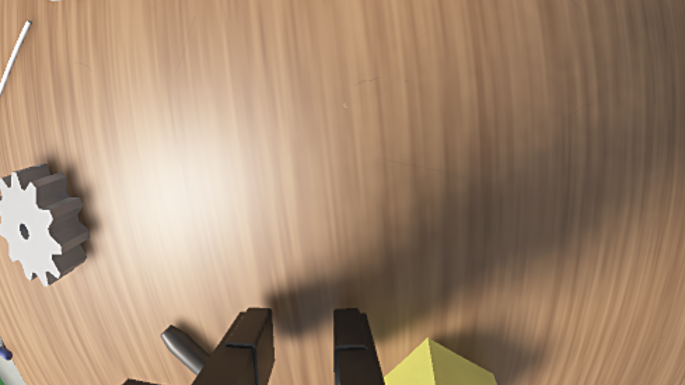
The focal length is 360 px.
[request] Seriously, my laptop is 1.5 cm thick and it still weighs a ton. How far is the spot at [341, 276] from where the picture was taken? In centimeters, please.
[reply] 12.3cm.
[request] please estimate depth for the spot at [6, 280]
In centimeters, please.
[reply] Depth: 15.1cm.
